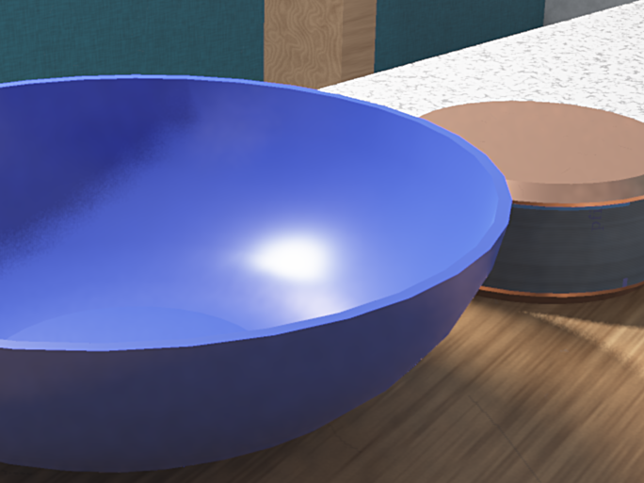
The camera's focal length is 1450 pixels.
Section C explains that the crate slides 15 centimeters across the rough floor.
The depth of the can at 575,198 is 38.6 centimeters.
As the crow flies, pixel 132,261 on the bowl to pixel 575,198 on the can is 12.1 centimeters.
